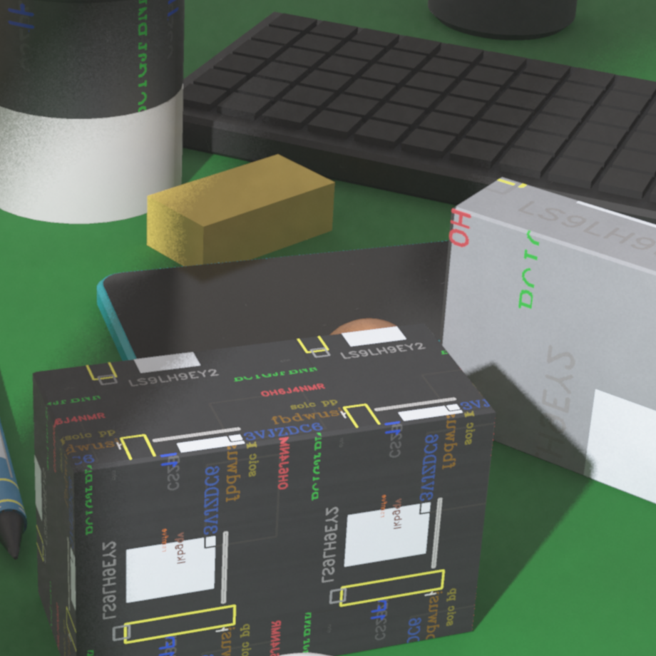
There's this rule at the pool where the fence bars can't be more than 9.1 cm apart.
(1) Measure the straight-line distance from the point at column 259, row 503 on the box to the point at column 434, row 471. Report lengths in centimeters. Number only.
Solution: 4.4
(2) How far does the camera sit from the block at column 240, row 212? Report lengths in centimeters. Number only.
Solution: 64.6
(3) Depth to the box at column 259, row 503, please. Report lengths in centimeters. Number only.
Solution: 43.8
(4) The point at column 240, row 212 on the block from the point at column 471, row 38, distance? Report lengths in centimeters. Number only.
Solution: 25.5
